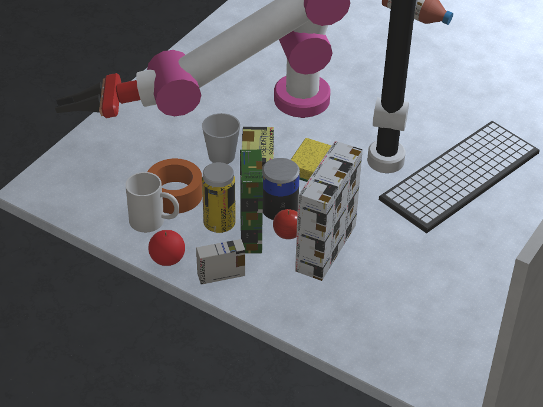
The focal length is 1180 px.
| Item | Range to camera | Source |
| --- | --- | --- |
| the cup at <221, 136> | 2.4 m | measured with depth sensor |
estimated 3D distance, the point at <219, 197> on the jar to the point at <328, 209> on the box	0.24 m
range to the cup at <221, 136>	2.4 m
